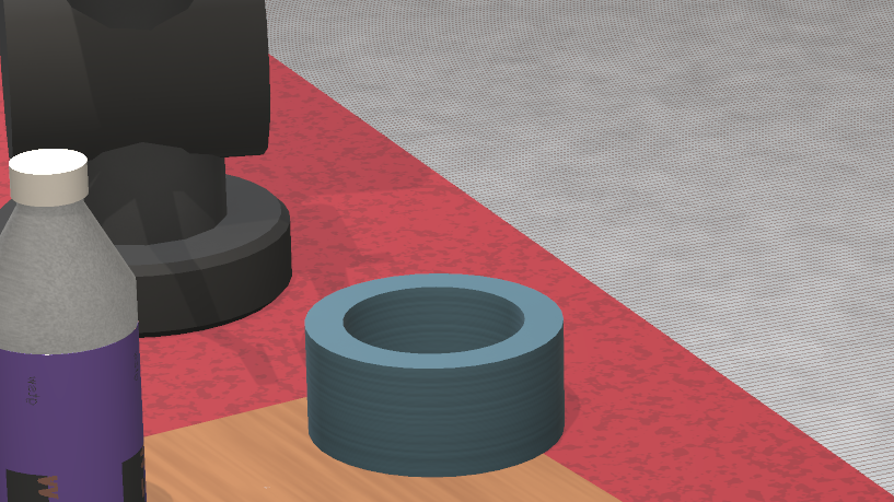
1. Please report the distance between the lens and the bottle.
about 1.52 m
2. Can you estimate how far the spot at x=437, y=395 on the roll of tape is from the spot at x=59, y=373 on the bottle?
about 0.18 m
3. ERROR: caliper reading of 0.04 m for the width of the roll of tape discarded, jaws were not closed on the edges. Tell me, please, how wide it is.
about 0.11 m
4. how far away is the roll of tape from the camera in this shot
about 1.62 m
